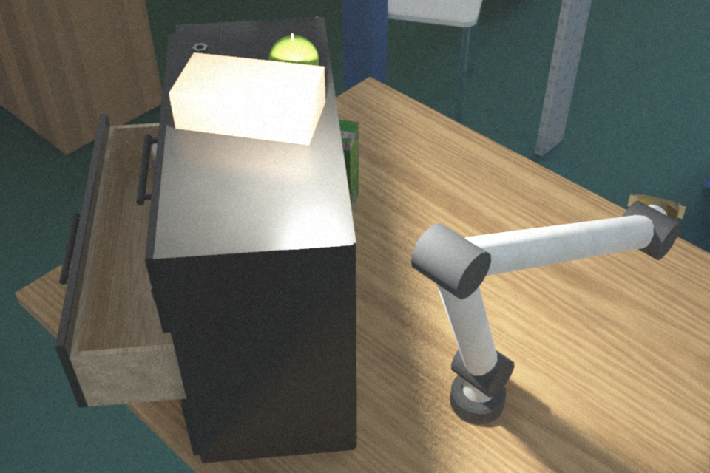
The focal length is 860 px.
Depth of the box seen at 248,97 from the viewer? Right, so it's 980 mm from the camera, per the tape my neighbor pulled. It's 980 mm.
